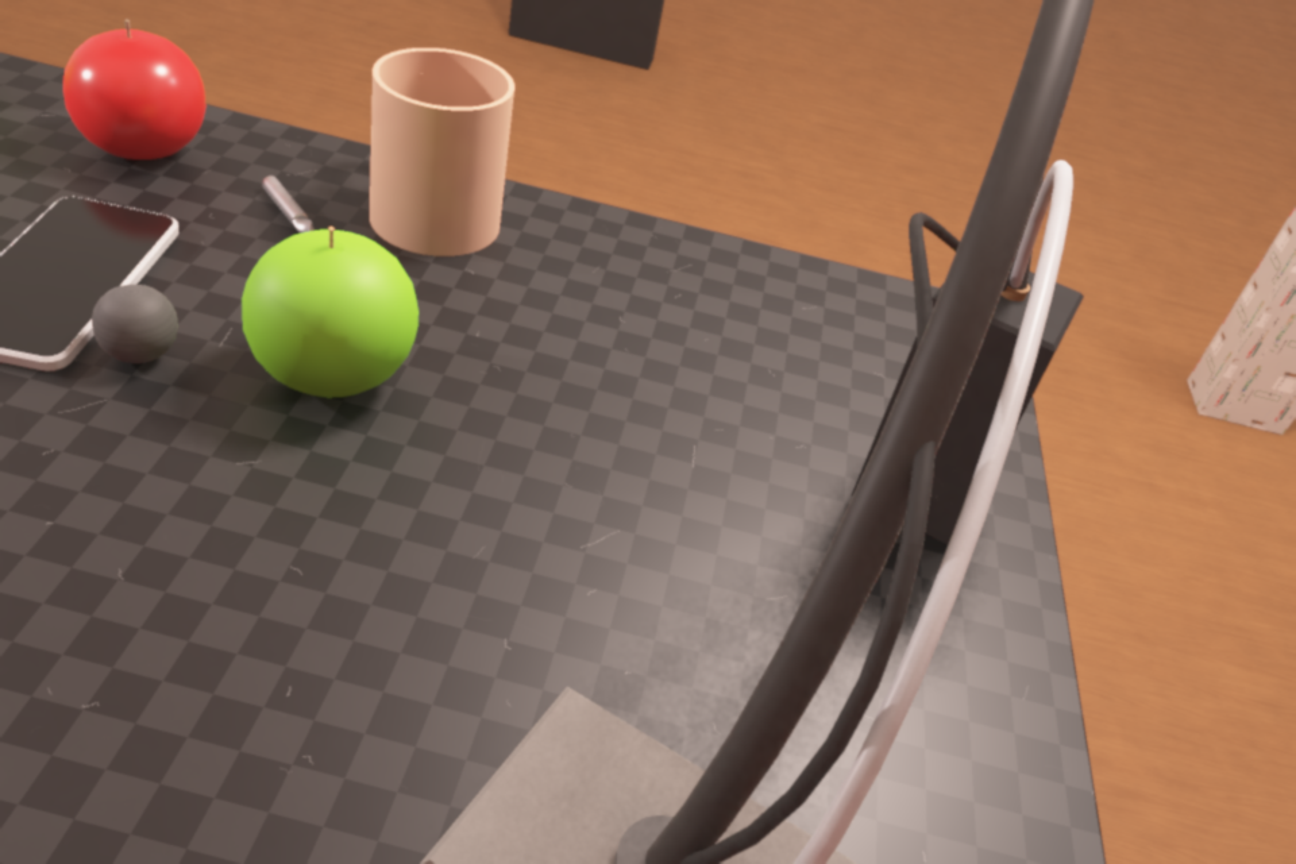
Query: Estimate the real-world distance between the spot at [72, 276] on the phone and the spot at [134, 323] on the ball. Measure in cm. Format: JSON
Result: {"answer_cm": 8.4}
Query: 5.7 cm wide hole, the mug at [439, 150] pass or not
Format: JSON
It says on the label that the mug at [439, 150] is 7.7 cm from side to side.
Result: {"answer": false}
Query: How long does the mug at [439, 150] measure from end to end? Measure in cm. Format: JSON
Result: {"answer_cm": 12.3}
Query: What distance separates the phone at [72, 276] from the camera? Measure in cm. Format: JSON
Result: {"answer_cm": 58.4}
